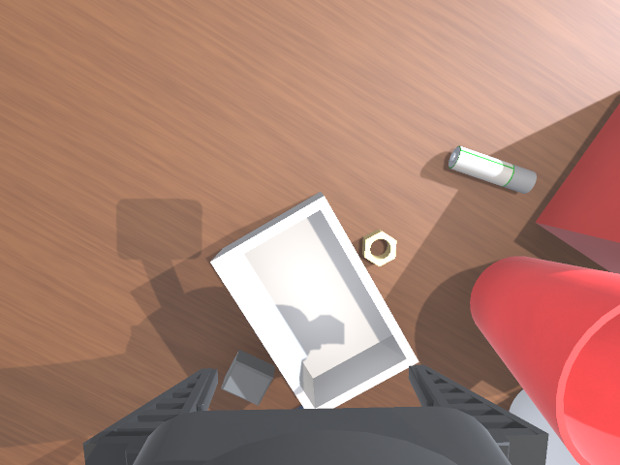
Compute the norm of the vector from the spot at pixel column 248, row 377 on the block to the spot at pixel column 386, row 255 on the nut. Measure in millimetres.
115 millimetres
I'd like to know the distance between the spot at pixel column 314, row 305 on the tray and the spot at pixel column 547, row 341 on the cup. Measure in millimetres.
134 millimetres
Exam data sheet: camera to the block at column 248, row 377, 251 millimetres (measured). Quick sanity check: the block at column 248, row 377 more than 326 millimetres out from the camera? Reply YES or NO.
NO
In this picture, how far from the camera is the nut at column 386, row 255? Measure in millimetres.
252 millimetres
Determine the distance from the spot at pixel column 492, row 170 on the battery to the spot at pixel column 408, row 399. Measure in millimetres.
162 millimetres
